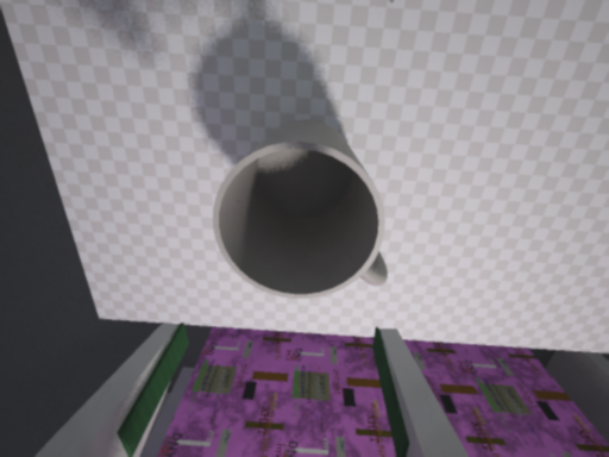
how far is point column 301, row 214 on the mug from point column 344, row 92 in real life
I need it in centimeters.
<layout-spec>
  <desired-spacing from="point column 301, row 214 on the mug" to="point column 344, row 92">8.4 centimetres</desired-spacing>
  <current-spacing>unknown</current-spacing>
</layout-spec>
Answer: 10.1cm
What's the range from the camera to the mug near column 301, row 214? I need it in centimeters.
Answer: 25cm
